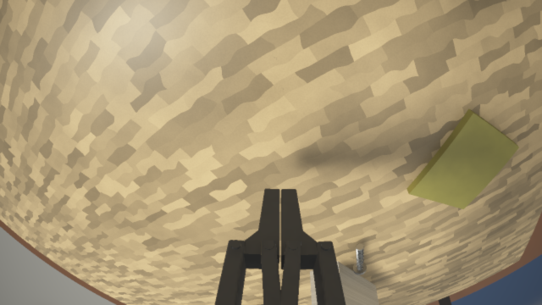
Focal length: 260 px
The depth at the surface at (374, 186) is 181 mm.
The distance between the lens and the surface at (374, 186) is 181 mm.
